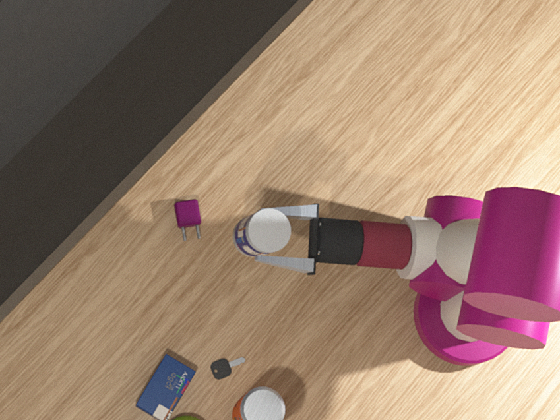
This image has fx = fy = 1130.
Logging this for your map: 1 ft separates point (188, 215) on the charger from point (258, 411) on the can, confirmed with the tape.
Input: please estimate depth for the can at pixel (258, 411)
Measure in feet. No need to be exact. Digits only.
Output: 4
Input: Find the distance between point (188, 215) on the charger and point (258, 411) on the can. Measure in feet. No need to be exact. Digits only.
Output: 1
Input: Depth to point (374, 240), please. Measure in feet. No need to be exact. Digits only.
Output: 5
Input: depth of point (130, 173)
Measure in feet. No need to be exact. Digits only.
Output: 8
